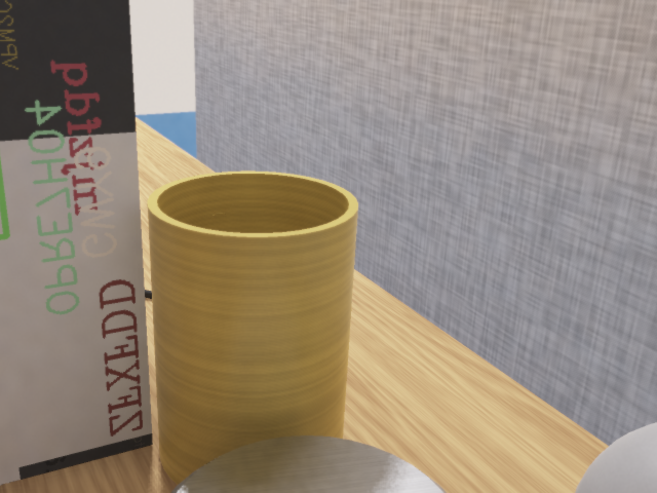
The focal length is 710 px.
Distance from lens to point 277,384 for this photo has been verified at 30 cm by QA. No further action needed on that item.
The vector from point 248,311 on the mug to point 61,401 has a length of 11 cm.
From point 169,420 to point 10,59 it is 17 cm.
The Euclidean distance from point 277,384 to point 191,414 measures 4 cm.
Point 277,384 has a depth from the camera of 30 cm.
